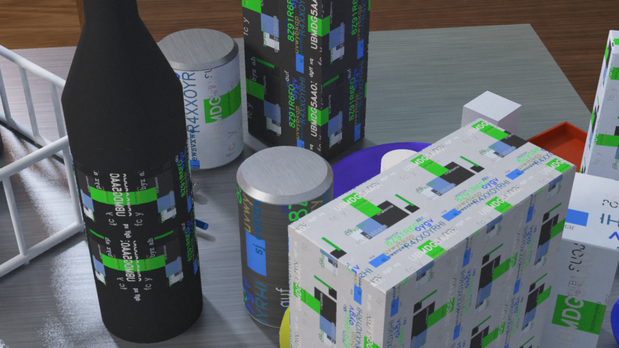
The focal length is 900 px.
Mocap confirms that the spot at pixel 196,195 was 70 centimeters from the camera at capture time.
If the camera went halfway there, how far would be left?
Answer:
35 centimeters.
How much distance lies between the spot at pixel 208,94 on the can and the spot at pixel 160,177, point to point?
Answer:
Around 19 centimeters.
